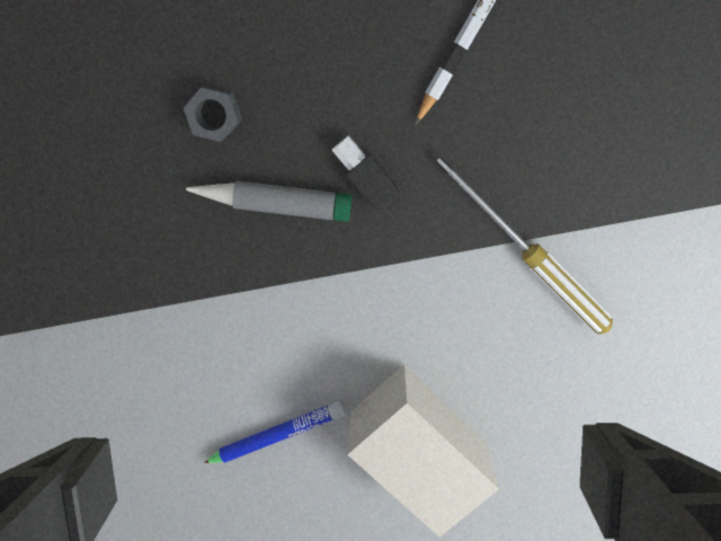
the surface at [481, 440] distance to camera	46 cm
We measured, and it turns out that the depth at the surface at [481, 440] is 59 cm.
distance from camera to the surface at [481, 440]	59 cm
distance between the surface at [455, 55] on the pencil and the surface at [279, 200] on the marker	16 cm
